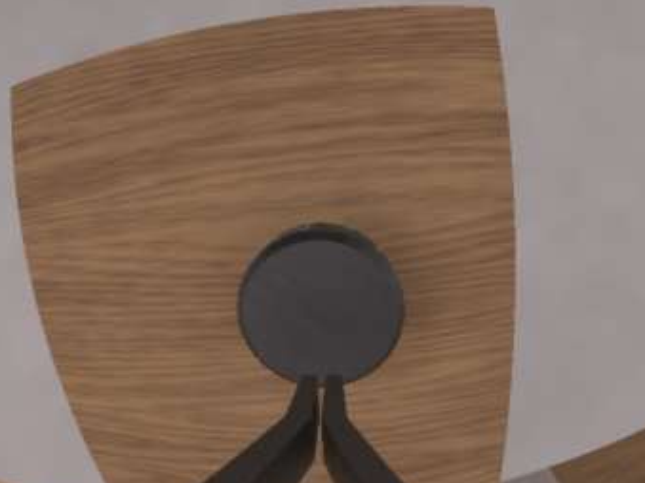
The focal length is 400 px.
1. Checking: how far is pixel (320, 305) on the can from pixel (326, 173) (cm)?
around 7.1 cm
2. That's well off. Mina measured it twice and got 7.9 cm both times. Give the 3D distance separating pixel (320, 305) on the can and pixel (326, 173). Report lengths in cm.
7.9 cm
